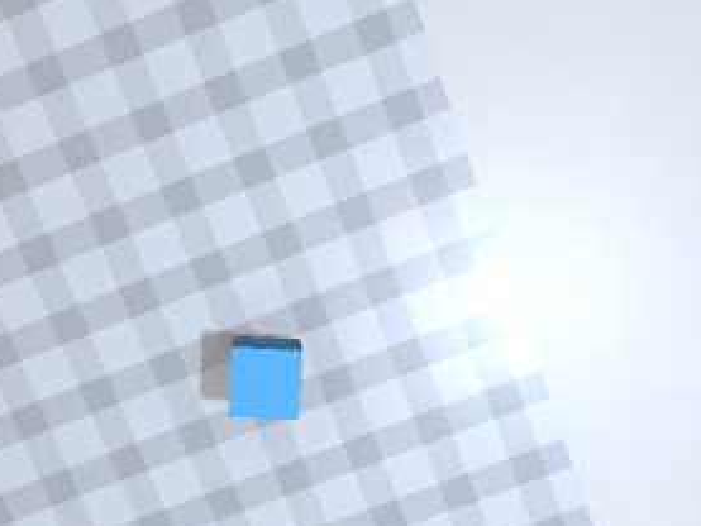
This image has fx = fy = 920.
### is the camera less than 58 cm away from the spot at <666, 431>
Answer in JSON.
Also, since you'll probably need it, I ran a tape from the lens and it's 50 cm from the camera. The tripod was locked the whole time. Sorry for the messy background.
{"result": true}

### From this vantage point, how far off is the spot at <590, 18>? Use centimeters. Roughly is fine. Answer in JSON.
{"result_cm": 48}

